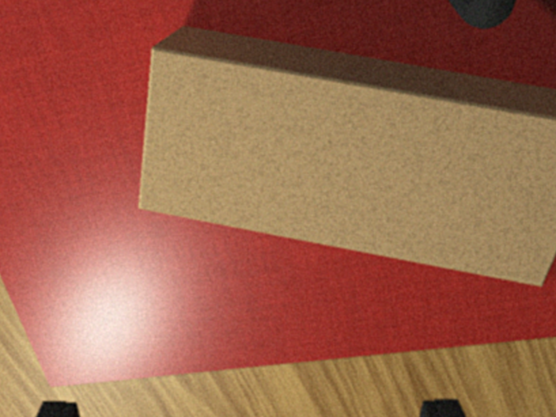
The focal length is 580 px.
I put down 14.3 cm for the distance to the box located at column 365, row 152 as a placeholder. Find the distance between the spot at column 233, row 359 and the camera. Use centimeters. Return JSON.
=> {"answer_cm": 27.4}
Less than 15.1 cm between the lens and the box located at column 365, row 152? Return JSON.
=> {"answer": false}
